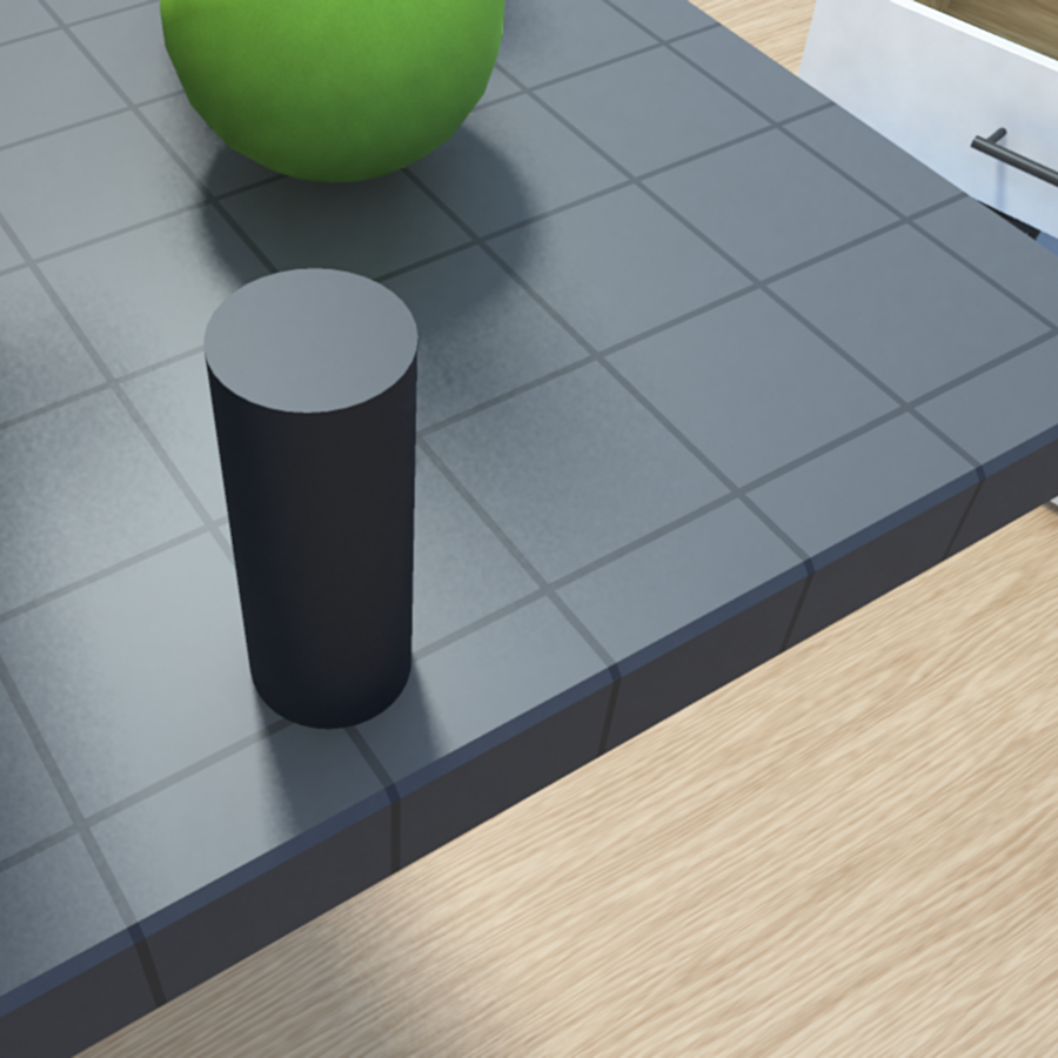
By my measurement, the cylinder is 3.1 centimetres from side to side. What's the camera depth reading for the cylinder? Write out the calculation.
Actual size = 3.1 cm (given)
Opposite edges: (226, 498), (414, 498)
Size in the image = 414 − 226 = 188 px
Focal length ≈ 1360 px
Depth = focal length × actual size / size in the image = 1360 × 3.1 / 188 = 22.4 cm
